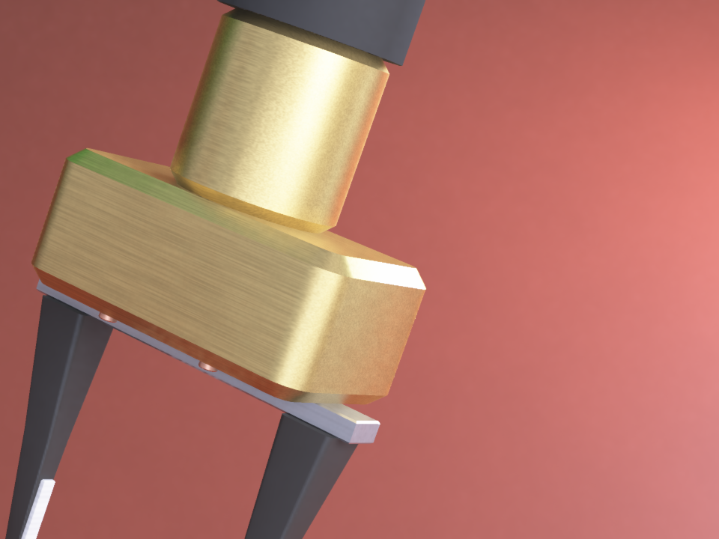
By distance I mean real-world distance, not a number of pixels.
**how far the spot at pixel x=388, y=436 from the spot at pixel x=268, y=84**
62.6 centimetres

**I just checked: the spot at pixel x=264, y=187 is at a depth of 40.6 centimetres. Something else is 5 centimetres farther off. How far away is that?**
45.6 centimetres

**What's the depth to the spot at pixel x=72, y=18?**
133.6 centimetres

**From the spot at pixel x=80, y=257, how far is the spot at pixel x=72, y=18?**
94.8 centimetres

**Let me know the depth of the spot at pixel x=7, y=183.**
114.6 centimetres

